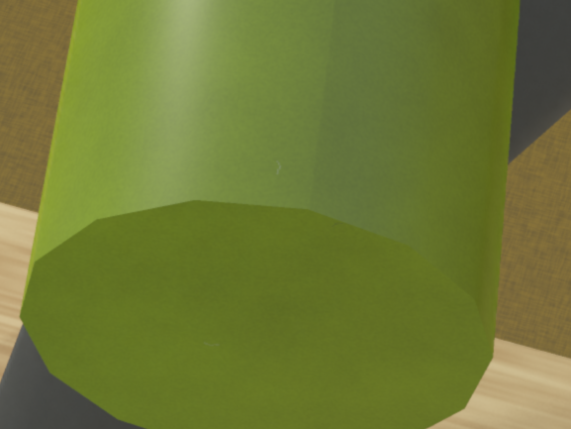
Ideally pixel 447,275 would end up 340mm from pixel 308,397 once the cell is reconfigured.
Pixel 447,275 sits 538mm from the camera.
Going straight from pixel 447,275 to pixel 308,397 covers 54mm.
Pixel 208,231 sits 533mm from the camera.
